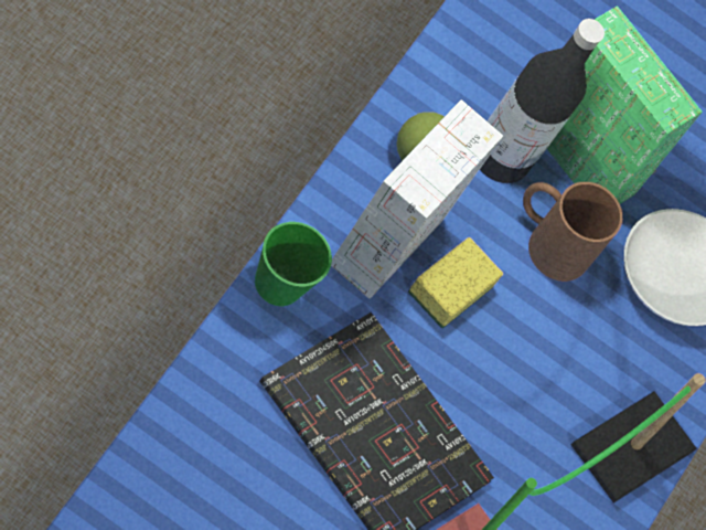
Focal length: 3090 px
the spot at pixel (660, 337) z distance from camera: 3.66 m
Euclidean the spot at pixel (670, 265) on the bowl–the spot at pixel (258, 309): 0.53 m
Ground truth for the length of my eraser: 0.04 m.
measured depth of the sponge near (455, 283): 3.56 m
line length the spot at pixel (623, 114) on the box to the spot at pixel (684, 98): 0.07 m
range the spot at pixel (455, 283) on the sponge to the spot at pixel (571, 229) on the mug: 0.15 m
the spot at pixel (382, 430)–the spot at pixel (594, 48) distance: 0.49 m
